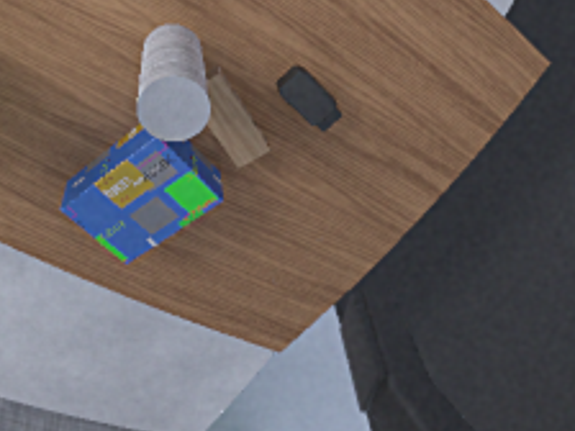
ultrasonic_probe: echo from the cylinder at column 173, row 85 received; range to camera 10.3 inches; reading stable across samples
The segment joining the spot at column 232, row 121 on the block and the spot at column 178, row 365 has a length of 11.5 inches.
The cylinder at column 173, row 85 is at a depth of 10.3 inches.
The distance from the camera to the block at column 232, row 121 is 14.1 inches.
